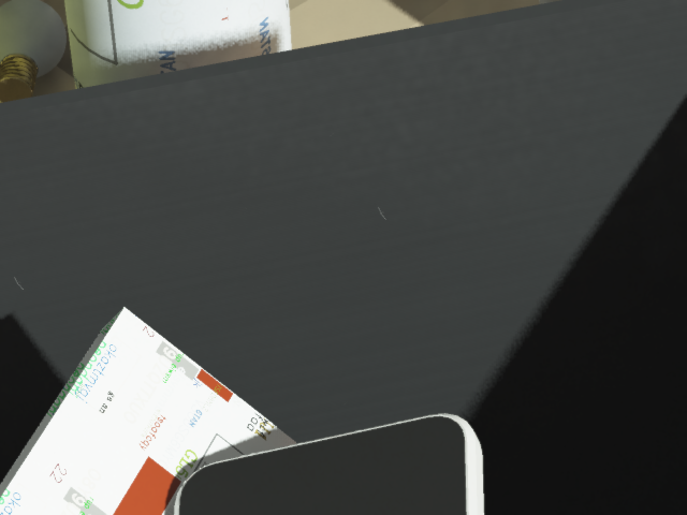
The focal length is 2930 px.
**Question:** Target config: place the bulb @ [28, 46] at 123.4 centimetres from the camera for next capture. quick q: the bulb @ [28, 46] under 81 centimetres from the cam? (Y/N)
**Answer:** N

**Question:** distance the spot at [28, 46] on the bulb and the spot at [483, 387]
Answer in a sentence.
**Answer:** The vector from the spot at [28, 46] on the bulb to the spot at [483, 387] has a length of 30.6 centimetres.

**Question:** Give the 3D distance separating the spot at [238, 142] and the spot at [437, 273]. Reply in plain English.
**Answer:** Straight-line distance, the spot at [238, 142] to the spot at [437, 273]: 7.7 centimetres.

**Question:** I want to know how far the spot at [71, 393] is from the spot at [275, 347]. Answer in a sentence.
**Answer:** The 3D distance between the spot at [71, 393] and the spot at [275, 347] comes to 11.2 centimetres.

